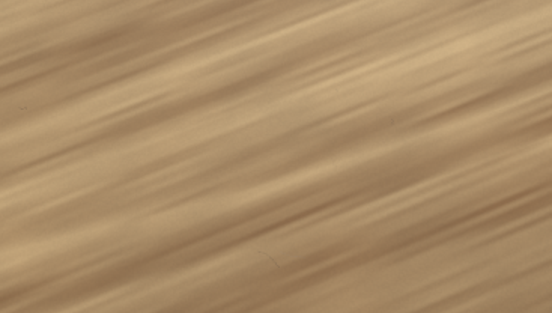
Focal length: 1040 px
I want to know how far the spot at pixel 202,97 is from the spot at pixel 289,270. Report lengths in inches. 2.6 inches
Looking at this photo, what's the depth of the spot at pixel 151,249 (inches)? 12.7 inches
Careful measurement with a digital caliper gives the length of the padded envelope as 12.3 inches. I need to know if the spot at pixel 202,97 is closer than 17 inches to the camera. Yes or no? yes
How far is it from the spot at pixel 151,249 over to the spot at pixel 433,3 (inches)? 5.1 inches
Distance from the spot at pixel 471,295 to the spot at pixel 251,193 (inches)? 3 inches
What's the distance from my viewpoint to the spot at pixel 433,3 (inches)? 14.3 inches
